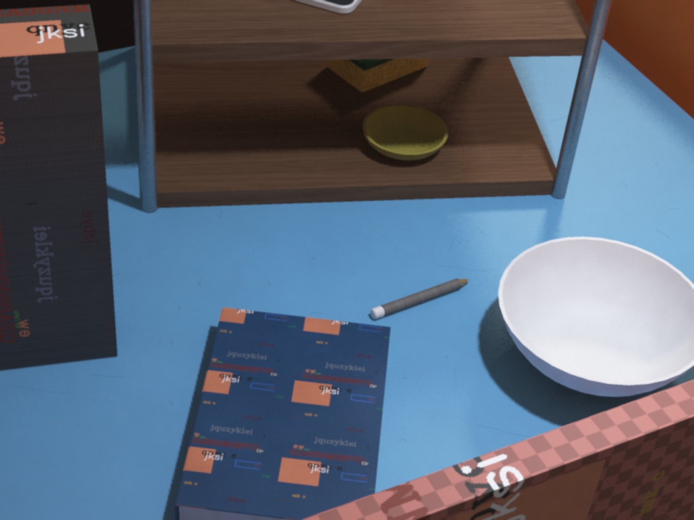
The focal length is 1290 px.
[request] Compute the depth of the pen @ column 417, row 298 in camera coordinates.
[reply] 1079 millimeters
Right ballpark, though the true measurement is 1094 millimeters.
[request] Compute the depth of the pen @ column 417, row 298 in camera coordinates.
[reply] 1094 millimeters
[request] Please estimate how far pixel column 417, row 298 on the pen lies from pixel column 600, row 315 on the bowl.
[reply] 157 millimeters
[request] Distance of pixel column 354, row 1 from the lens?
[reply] 1115 millimeters
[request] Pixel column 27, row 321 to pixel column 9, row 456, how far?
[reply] 103 millimeters
